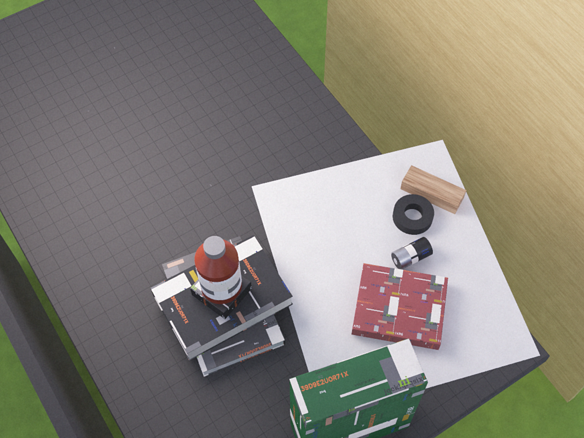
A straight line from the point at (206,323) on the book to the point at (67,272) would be 26.9 centimeters long.
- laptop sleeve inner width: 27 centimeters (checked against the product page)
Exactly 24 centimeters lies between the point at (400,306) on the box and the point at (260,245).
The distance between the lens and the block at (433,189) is 139.4 centimeters.
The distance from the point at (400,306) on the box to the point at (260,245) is 24 centimeters.
